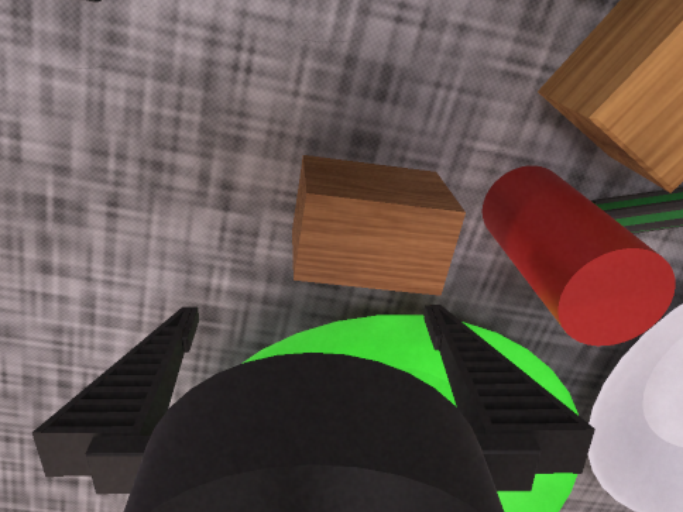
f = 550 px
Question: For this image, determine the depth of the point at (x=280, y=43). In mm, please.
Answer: 207

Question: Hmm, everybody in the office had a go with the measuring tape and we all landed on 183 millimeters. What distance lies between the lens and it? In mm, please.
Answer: 183

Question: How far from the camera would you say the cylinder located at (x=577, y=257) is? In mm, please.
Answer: 157

